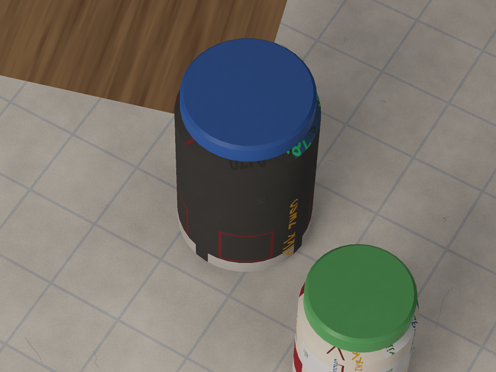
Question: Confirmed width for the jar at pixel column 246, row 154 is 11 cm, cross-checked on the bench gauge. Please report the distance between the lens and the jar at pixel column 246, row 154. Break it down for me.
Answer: Real size ≈ 11.0 cm, as given
Opposite edges: (175, 155), (317, 155)
Apparent size = 317 − 175 = 142 px
Focal length ≈ 1770 px
Distance = focal length × real size / apparent size = 1770 × 11.0 / 142 = 137.1 cm
